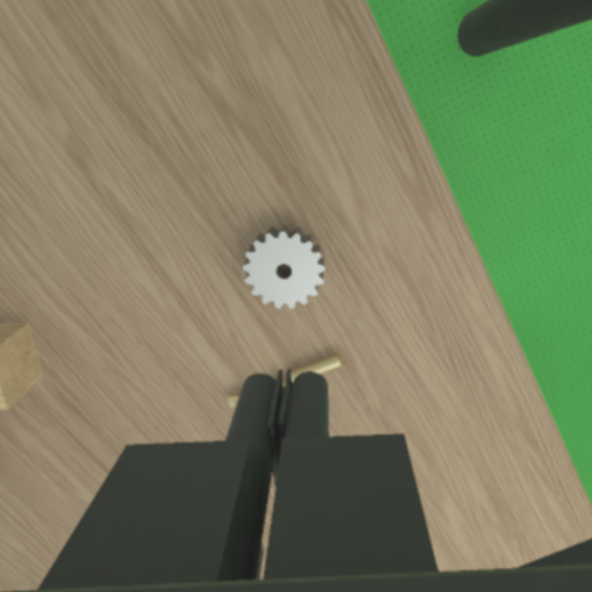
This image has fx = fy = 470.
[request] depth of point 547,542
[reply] 0.356 m
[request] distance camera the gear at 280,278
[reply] 0.268 m
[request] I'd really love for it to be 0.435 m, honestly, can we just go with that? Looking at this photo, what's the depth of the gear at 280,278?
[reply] 0.268 m
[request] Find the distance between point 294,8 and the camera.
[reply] 0.233 m
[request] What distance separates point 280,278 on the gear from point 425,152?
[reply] 0.107 m
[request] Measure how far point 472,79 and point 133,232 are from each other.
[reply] 0.985 m
